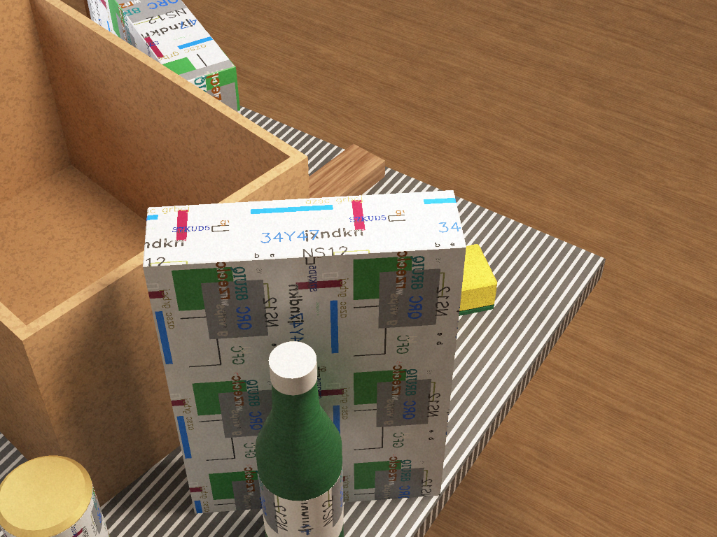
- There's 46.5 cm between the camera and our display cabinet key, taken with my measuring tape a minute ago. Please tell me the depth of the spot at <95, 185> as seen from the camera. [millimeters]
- About 1116 millimetres
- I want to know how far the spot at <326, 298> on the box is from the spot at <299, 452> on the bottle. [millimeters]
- About 105 millimetres
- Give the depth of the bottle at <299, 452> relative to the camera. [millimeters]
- About 689 millimetres
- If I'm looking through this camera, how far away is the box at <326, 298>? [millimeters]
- About 671 millimetres
